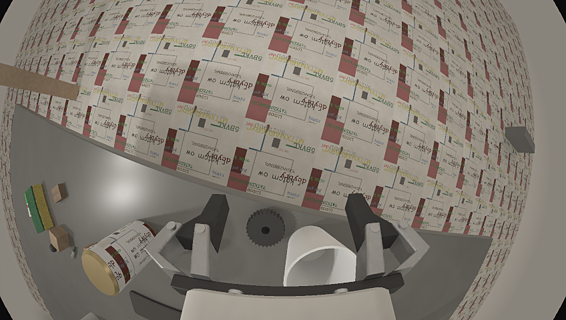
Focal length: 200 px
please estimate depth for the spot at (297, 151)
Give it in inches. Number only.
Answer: 38.5
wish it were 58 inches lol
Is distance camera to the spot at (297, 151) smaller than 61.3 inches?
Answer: Yes.
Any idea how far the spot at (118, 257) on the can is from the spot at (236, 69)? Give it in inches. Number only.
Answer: 38.5
